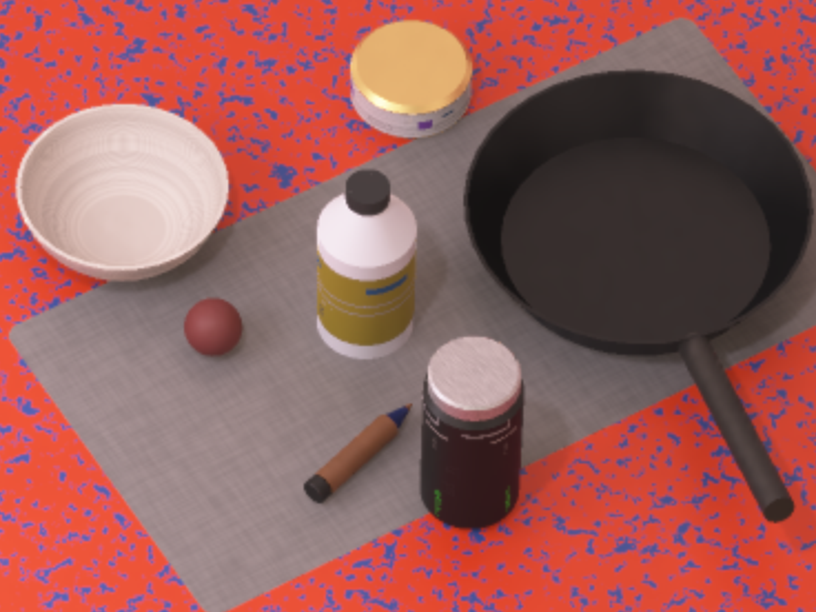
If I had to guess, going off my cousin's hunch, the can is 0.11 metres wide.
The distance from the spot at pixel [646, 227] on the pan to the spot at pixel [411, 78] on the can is 0.2 metres.
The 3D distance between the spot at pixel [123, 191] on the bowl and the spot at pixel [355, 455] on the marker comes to 0.29 metres.
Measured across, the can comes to 0.08 metres.
